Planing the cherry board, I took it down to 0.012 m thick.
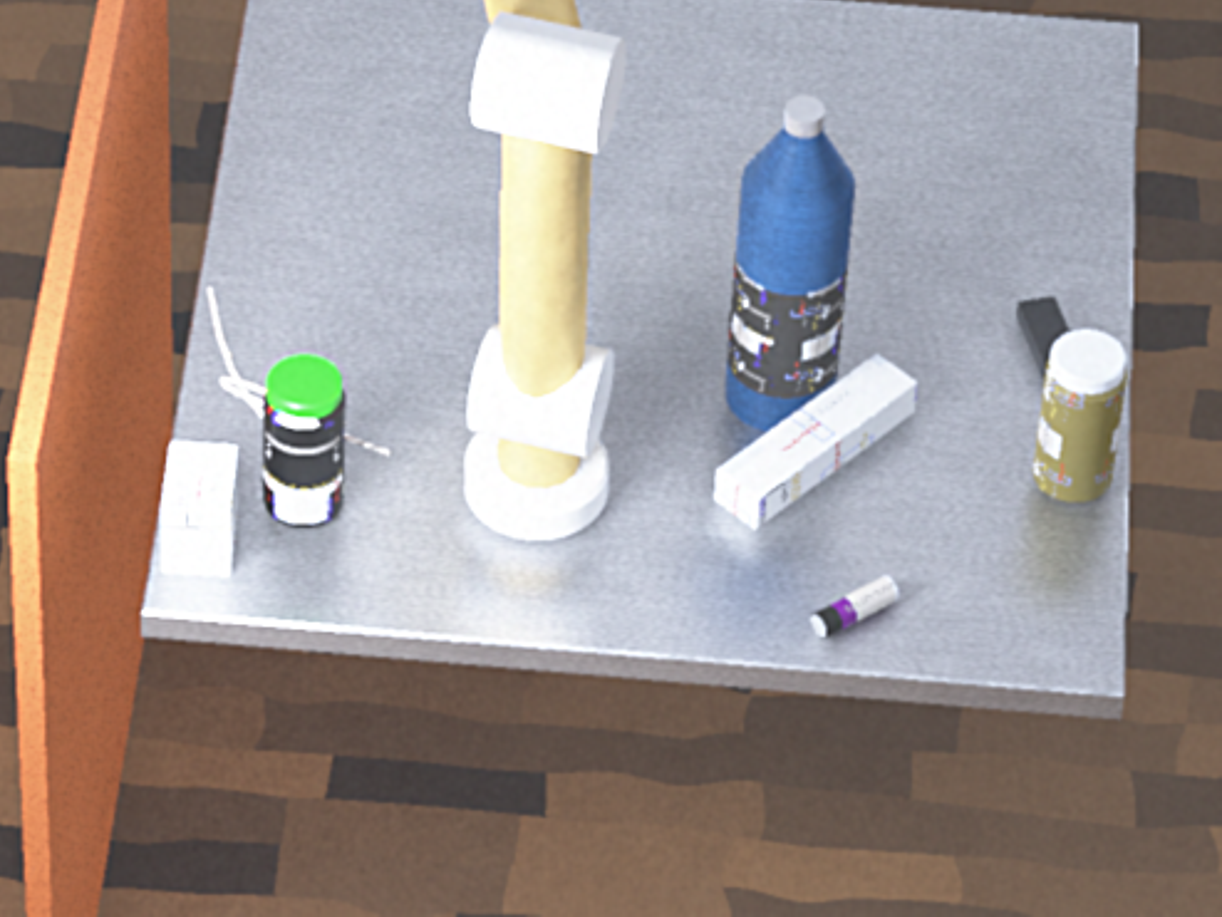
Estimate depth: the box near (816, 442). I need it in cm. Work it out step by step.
Physical size ~ 5.2 cm
Edges: (796, 414), (836, 468)
Size in the image = sqrt((836 - 796)**2 + (468 - 414)**2) = 67 px
Focal length ~ 6150 px
Distance from the camera = focal length * physical size / size in the image = 6150 * 5.2 / 67 = 477.3 cm
